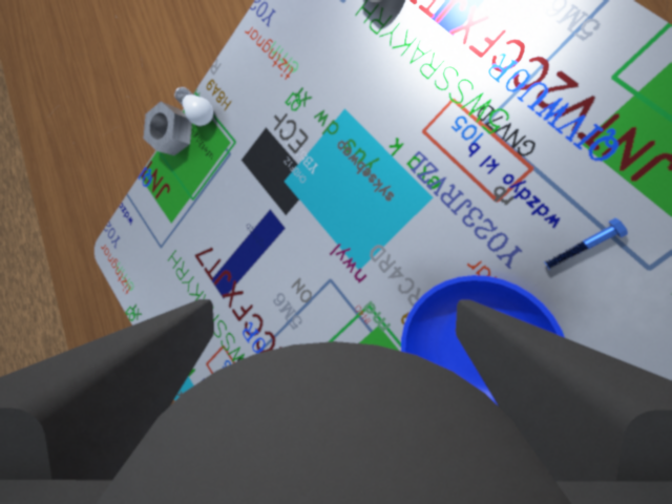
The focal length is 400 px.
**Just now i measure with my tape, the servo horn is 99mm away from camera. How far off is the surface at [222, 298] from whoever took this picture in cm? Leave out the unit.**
35.1

